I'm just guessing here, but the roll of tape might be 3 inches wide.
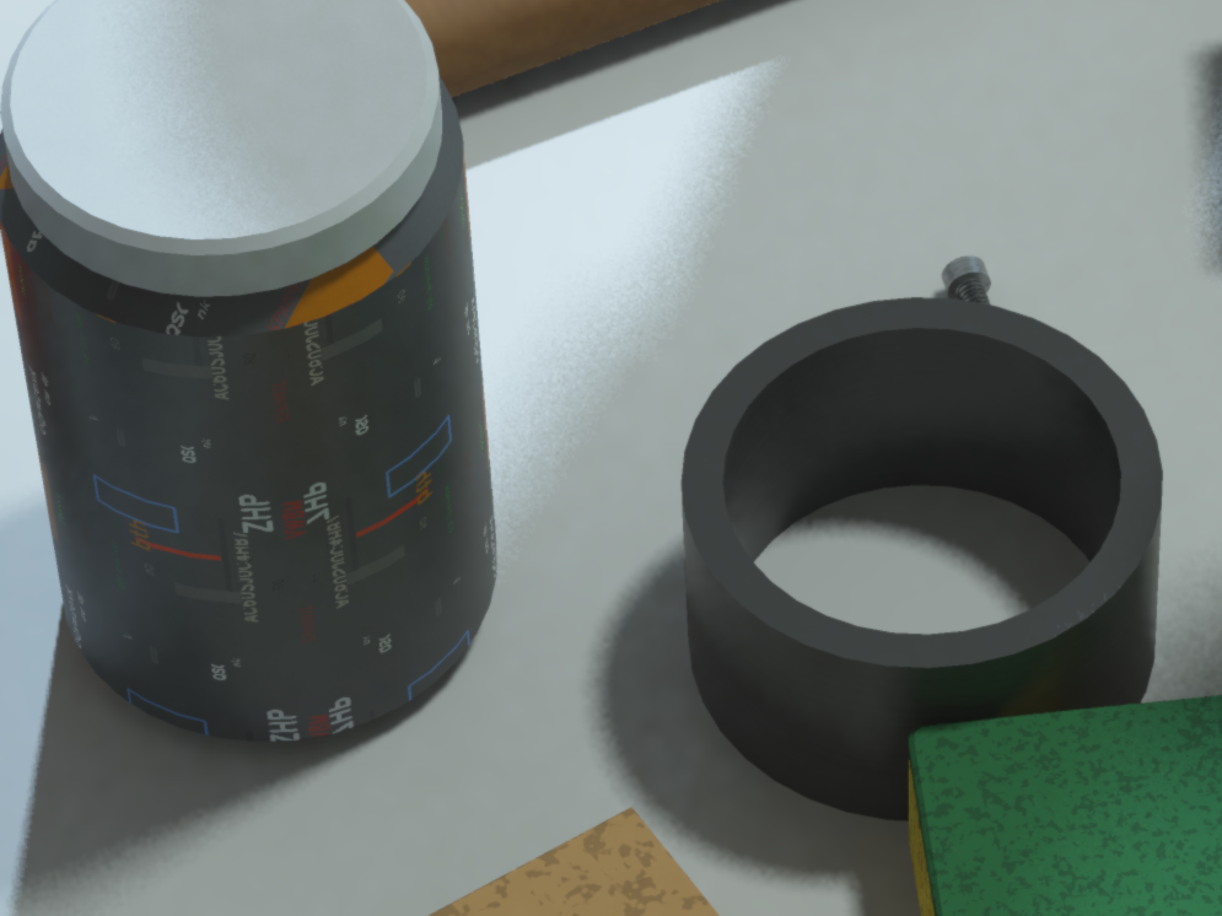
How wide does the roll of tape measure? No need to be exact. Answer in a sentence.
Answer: Width-wise, the roll of tape comes in at 4 inches.
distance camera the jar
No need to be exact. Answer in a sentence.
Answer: The z-distance from the camera to the jar is 44 inches.
